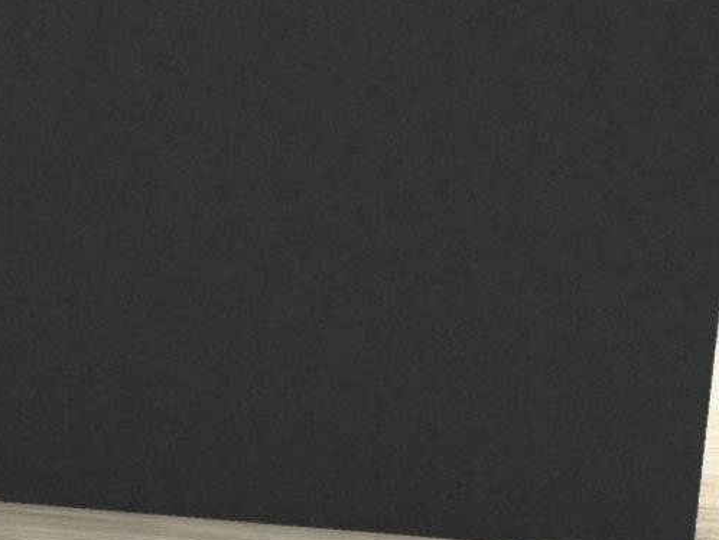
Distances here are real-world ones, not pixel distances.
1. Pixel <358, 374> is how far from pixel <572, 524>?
Roughly 6.4 centimeters.
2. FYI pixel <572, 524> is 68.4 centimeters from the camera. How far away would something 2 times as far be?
136.8 centimeters.
